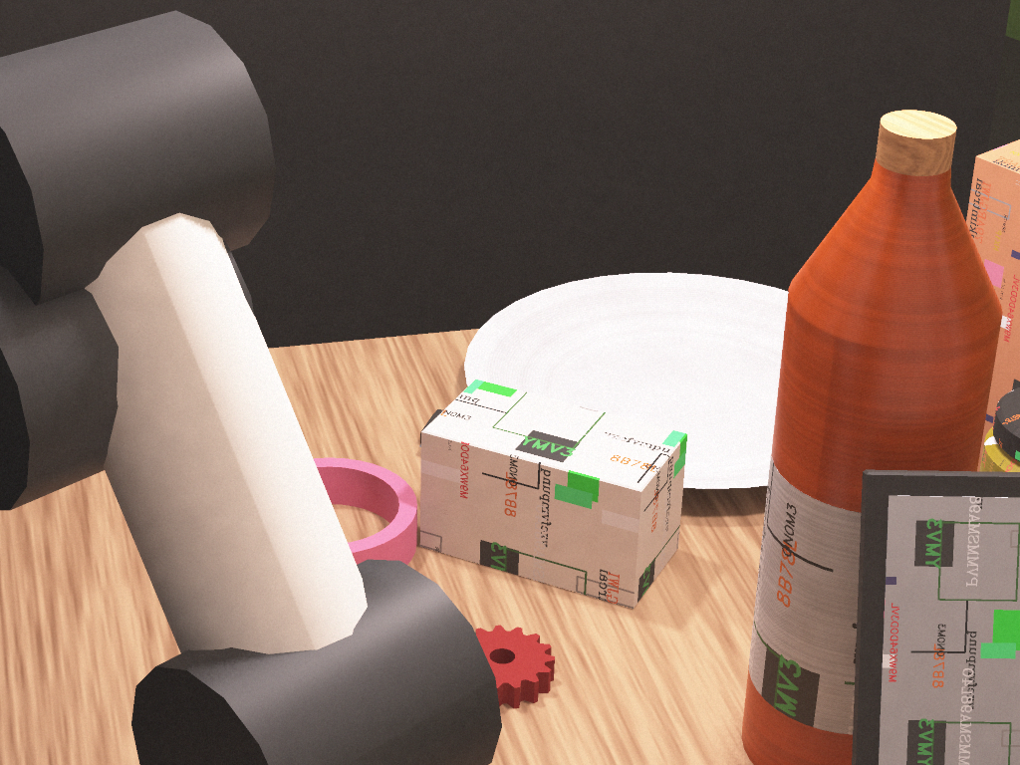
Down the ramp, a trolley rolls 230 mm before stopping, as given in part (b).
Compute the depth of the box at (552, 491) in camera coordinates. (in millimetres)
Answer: The depth is 1062 mm.
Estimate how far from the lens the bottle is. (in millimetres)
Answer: About 851 mm from the camera.
